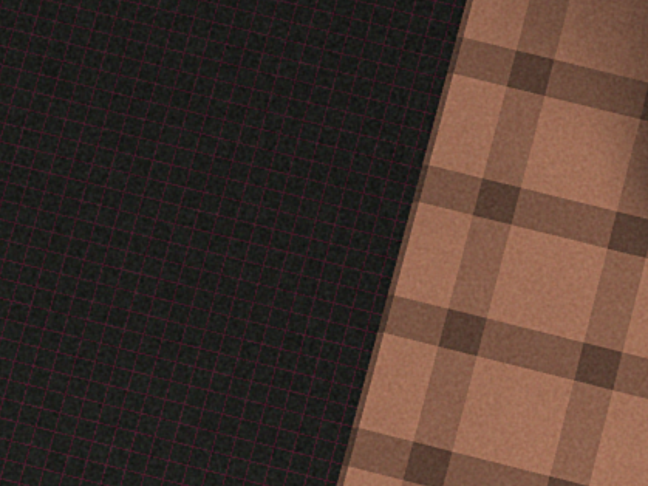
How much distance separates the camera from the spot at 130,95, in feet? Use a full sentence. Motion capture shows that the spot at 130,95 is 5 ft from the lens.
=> The range from the camera to the spot at 130,95 is 5 ft.
